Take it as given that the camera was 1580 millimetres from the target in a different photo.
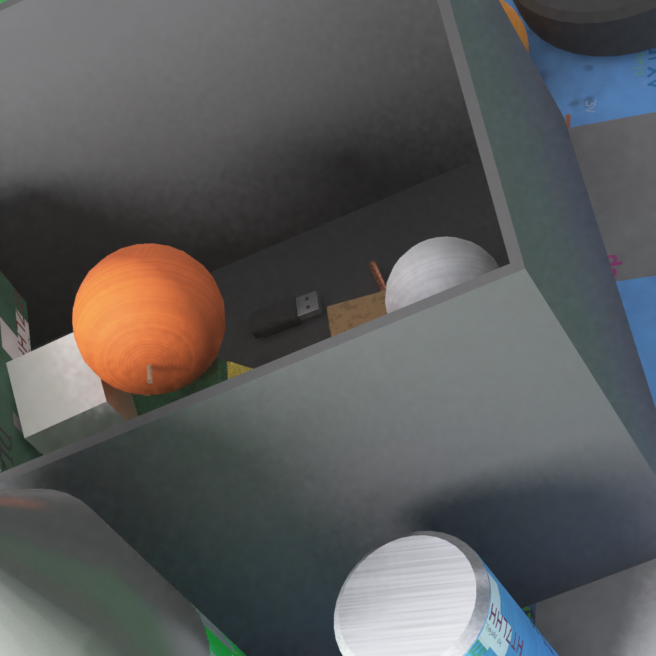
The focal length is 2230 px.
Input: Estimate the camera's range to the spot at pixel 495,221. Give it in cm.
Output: 111.1 centimetres
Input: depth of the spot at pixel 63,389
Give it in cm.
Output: 102.6 centimetres
